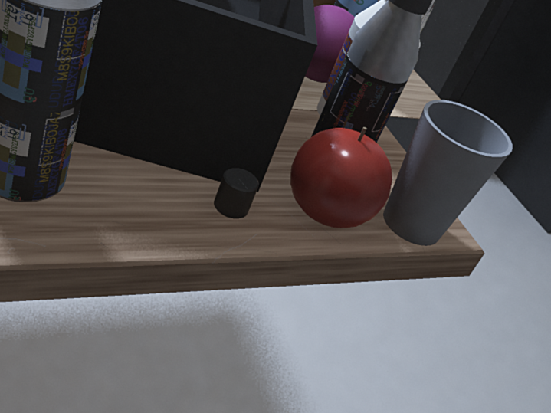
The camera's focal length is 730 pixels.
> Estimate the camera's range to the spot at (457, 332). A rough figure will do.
around 1.73 m
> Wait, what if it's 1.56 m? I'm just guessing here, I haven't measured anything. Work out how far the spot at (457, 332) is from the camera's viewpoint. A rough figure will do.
around 1.73 m
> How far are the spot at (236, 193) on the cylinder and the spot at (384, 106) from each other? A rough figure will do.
around 0.14 m
